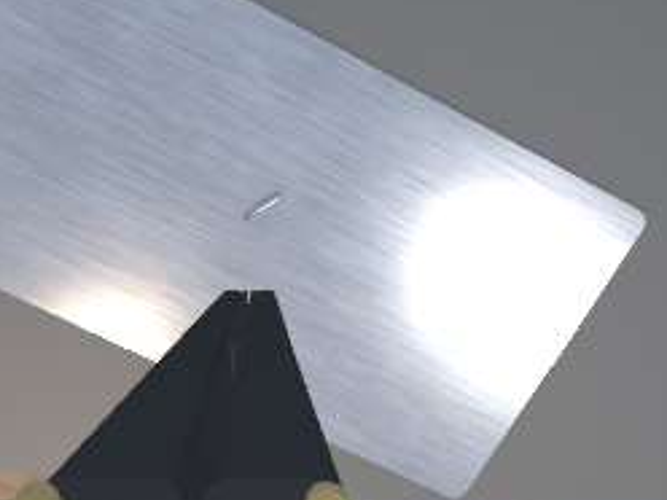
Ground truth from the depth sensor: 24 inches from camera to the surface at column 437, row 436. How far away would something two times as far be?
48 inches.
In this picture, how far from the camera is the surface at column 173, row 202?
Roughly 20.2 inches.
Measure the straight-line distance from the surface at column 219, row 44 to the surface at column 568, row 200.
Roughly 12.6 inches.
